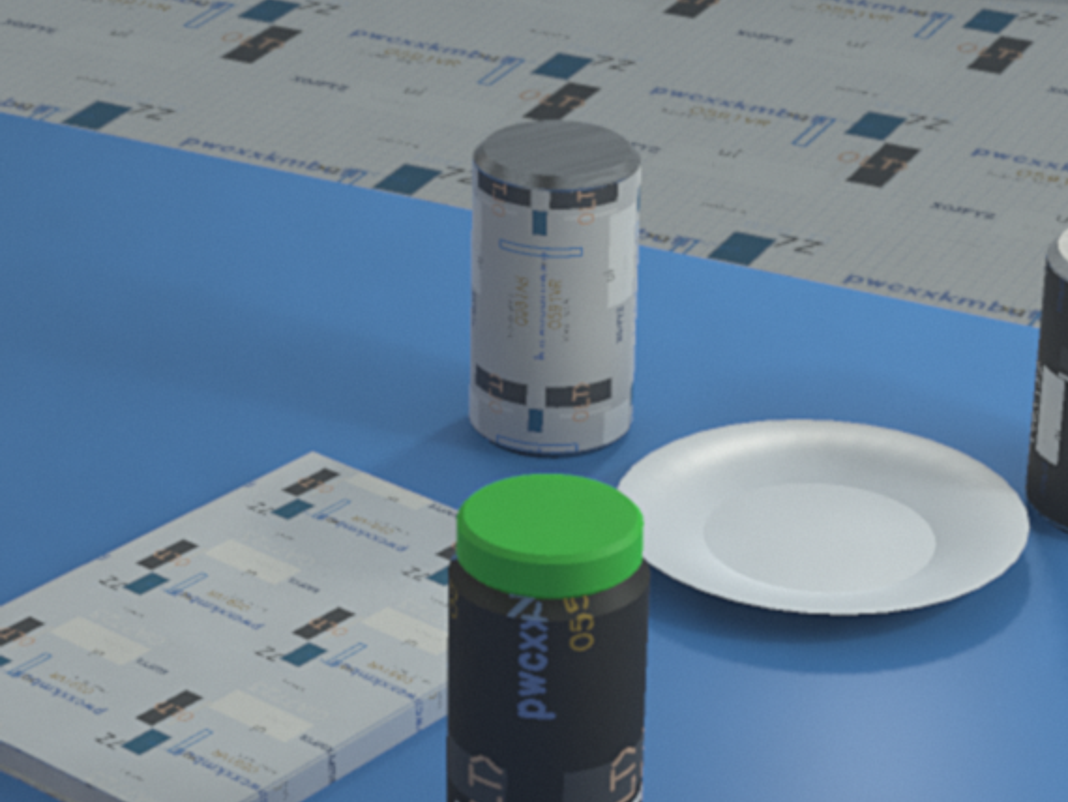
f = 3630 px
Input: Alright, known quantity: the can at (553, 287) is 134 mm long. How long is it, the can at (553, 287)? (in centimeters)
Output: 13.4 cm
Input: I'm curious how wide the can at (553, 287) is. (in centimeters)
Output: 6.5 cm
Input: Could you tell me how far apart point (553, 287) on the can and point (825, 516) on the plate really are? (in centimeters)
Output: 13.8 cm
